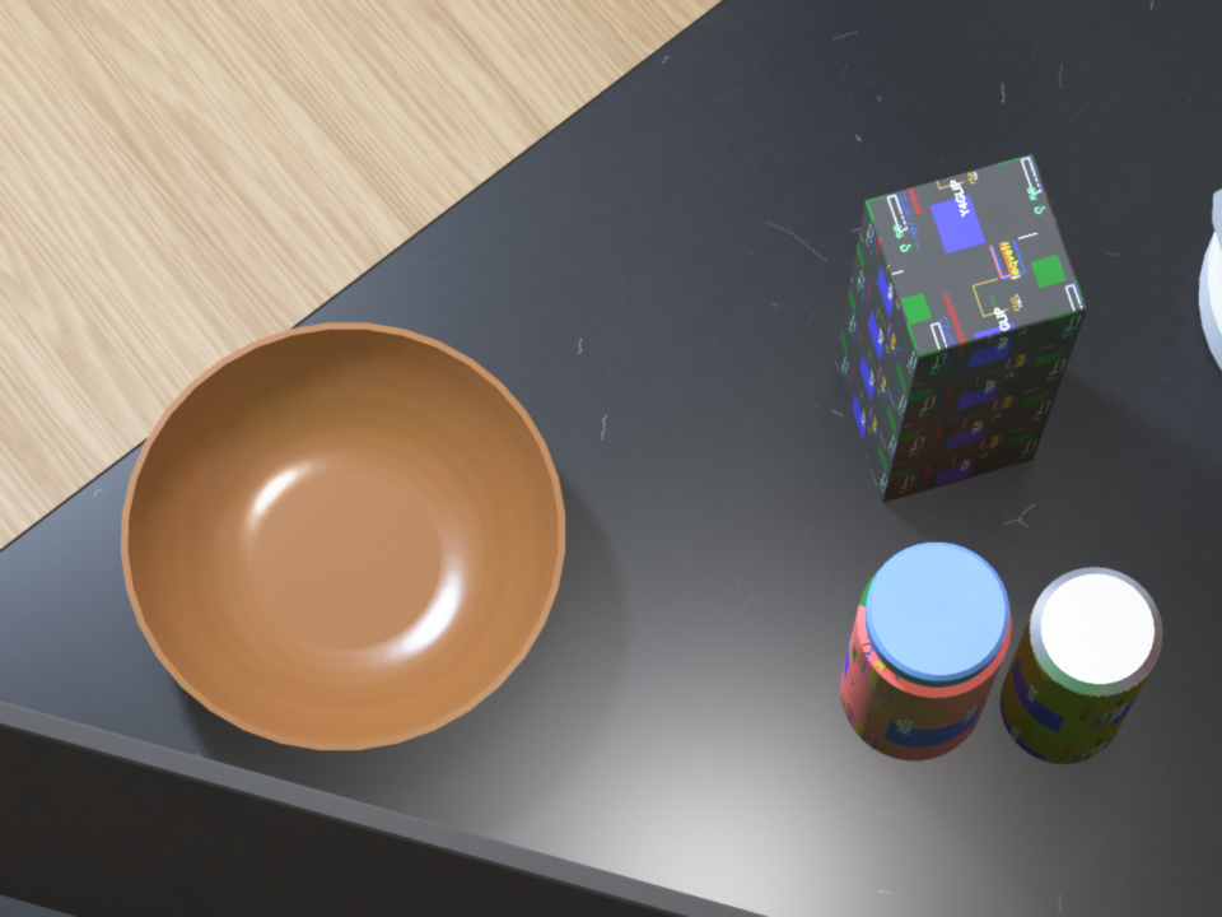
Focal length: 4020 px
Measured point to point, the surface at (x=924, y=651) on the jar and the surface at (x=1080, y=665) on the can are 0.06 m apart.
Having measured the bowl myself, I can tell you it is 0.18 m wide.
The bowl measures 0.18 m across.
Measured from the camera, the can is 1.53 m away.
